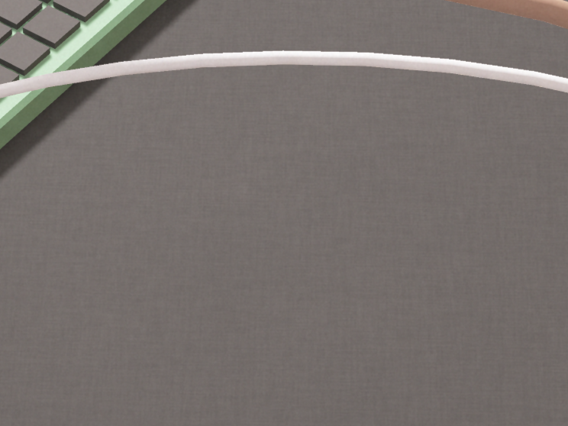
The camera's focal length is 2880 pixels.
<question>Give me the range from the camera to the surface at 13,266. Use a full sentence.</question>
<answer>The camera depth at the surface at 13,266 is 105.9 centimetres.</answer>
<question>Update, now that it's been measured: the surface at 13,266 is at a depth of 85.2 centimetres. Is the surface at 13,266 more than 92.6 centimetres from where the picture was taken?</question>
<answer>no</answer>
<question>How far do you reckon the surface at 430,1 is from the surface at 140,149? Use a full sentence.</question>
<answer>Measured point to point, the surface at 430,1 and the surface at 140,149 are 11.6 centimetres apart.</answer>
